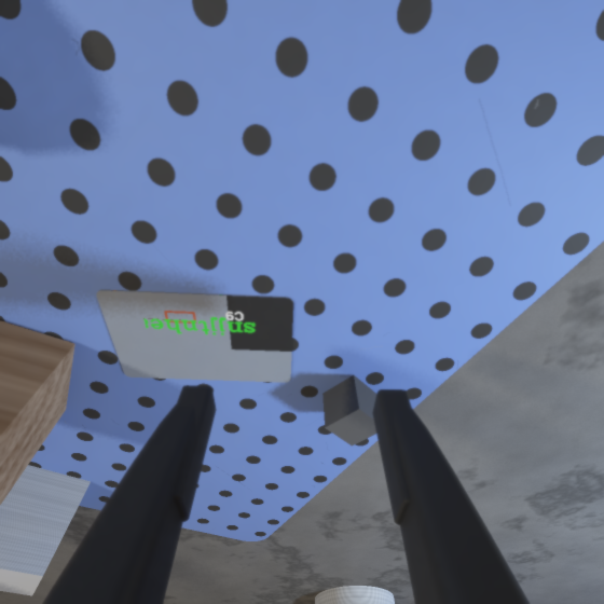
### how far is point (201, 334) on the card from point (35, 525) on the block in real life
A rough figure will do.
Estimated: 7 in.

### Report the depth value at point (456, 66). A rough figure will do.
About 4 in.

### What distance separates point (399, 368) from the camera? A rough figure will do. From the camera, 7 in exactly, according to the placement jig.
7 in from the camera.

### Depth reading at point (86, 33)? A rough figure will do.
That's 4 in.

